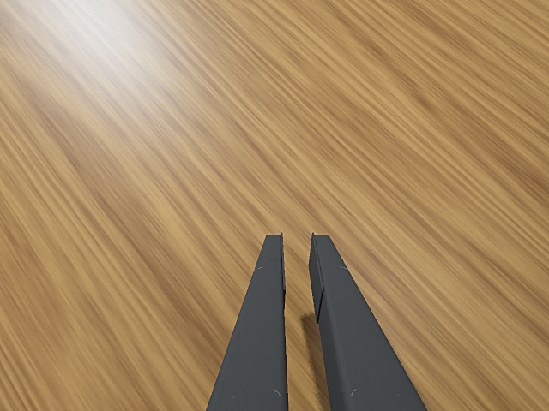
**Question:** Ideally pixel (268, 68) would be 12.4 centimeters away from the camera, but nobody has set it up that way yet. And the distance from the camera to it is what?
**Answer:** 15.8 centimeters

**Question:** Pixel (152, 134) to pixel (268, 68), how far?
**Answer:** 6.7 centimeters

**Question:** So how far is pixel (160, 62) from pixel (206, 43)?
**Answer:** 2.6 centimeters

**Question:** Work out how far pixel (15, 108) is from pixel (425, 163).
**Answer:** 20.1 centimeters

